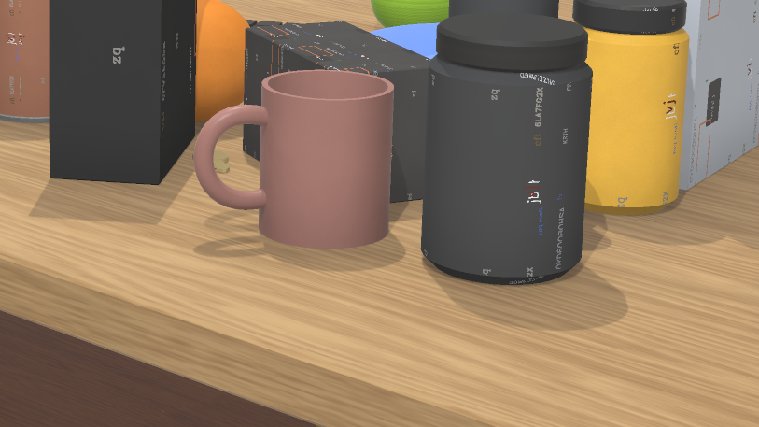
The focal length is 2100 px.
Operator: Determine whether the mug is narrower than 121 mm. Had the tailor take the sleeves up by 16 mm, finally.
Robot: Yes
